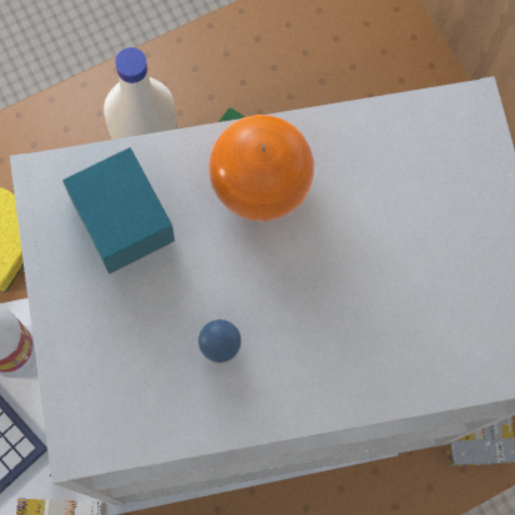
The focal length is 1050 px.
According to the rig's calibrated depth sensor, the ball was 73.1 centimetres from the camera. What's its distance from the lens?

73.1 centimetres.

